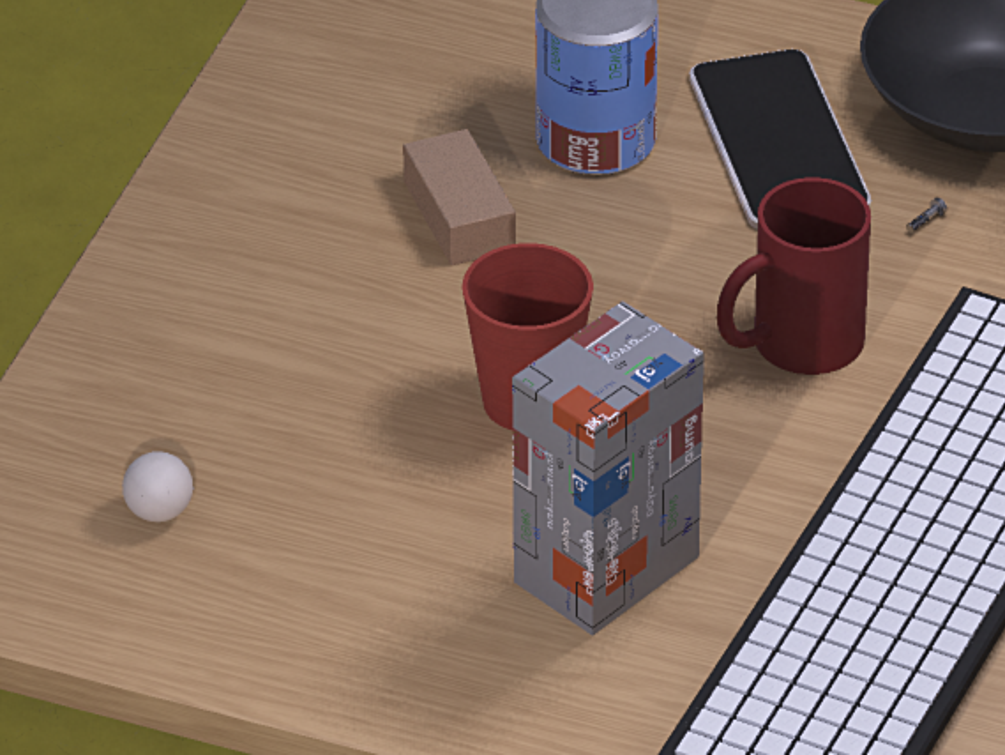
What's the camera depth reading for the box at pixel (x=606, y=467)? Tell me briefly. 3.02 m.
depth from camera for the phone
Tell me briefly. Depth: 3.43 m.
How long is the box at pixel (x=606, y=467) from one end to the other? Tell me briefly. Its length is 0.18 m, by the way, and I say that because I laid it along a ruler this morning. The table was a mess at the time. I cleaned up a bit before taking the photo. The stated value is 0.18 m.
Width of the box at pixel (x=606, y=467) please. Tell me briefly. 0.11 m wide.
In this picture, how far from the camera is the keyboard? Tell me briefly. Depth: 3.11 m.
